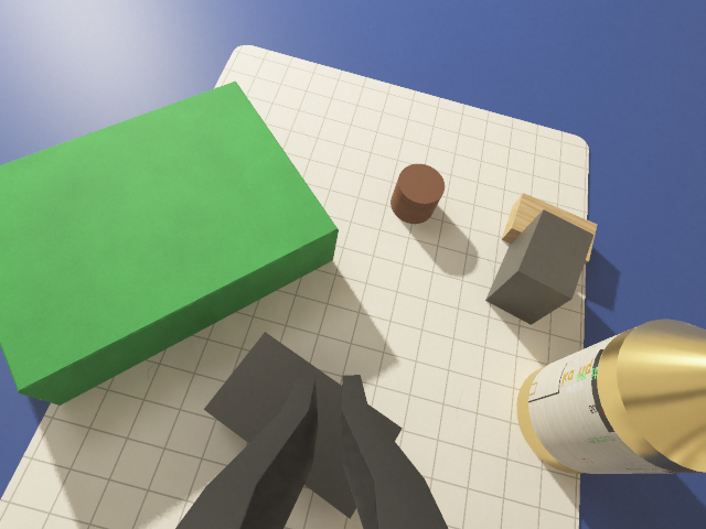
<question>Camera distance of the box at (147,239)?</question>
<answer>235 mm</answer>
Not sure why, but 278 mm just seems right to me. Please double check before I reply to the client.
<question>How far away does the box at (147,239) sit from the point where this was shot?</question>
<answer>235 mm</answer>
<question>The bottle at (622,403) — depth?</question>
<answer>178 mm</answer>
